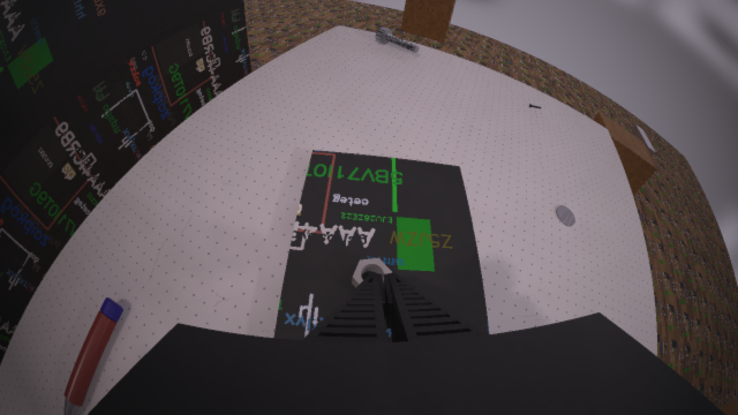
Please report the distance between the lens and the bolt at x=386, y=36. It's roughly 39.1 centimetres from the lens.
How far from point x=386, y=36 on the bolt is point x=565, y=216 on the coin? It comes to 36.2 centimetres.
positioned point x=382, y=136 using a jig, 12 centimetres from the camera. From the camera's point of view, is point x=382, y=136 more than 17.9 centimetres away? Nope.
